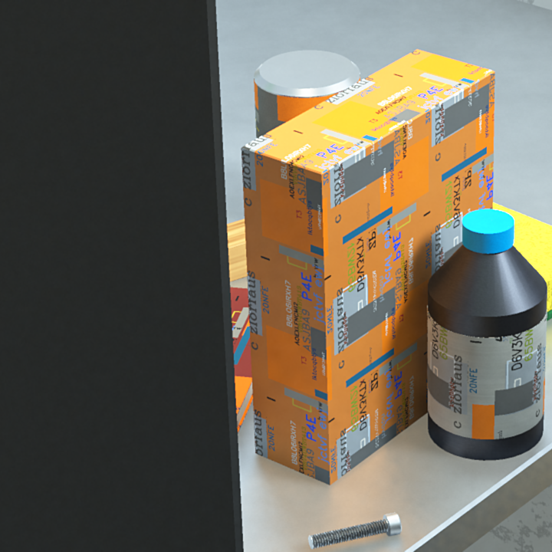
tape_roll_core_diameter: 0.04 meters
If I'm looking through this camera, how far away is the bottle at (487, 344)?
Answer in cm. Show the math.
Physical size ≈ 6.8 cm
Opposite edges: (428, 335), (546, 335)
Size in pixels = 546 − 428 = 118 px
Focal length ≈ 2240 px
Depth = focal length × physical size / size in pixels = 2240 × 6.8 / 118 = 129.1 cm
